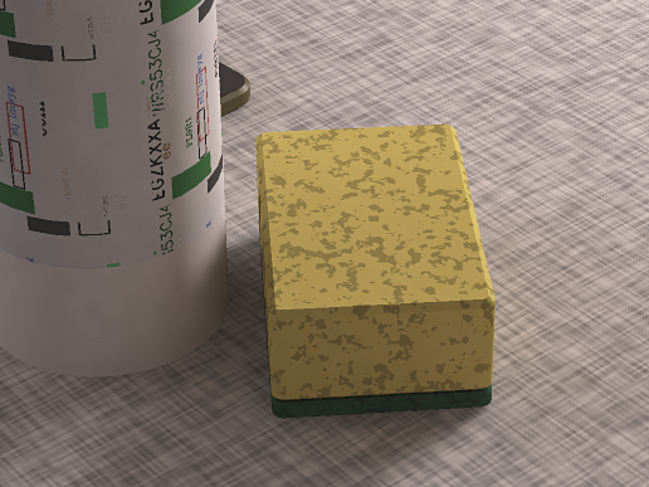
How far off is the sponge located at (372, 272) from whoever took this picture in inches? ~23.4 inches
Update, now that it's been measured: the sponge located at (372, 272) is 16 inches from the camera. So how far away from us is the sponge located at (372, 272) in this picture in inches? 16 inches
